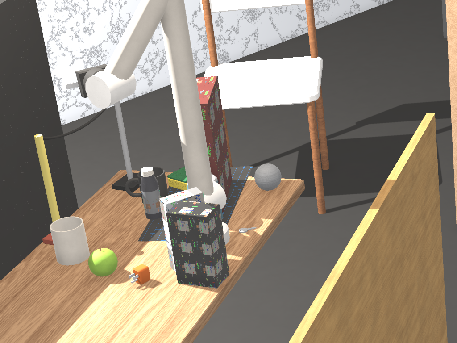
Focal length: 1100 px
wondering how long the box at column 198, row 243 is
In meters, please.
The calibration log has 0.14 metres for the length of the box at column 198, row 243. 0.14 metres
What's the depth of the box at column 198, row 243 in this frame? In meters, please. 1.76 metres
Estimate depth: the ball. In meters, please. 2.06 metres
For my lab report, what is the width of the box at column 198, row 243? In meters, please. 0.09 metres
